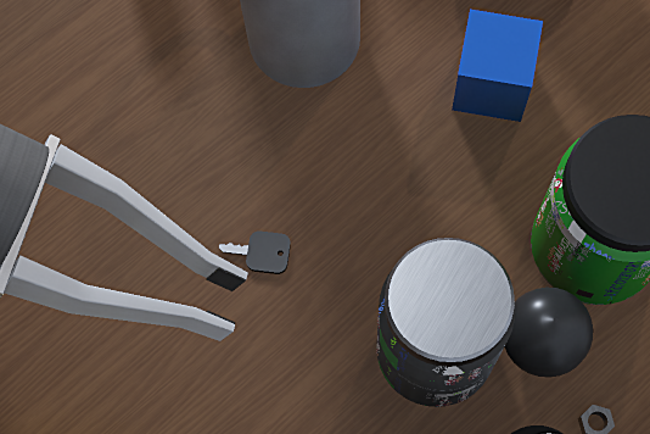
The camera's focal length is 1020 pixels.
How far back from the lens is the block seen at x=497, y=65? 26.2 inches
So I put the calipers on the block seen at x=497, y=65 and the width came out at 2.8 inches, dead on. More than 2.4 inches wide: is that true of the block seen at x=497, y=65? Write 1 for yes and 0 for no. 1
